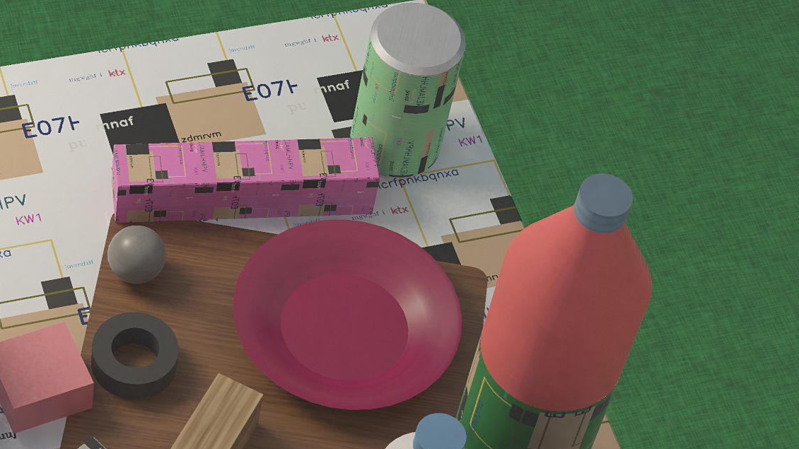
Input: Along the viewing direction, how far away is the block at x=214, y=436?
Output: 1.52 m
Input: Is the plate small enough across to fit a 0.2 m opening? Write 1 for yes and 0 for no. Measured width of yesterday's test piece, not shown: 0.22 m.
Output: 1
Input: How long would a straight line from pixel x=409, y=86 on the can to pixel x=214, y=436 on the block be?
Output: 0.28 m
